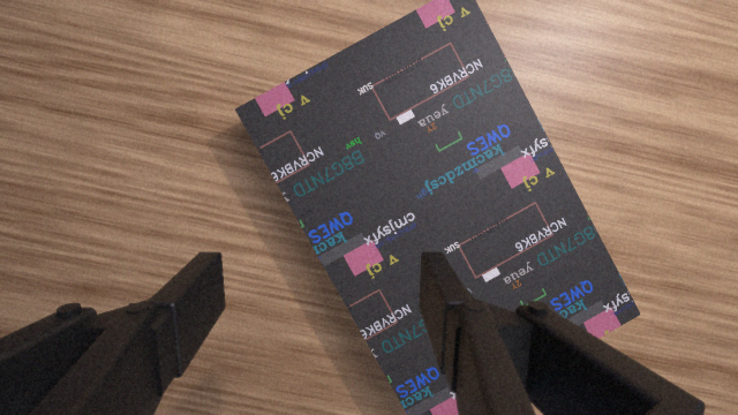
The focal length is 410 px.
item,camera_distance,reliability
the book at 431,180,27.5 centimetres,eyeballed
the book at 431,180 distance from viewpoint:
23.8 centimetres
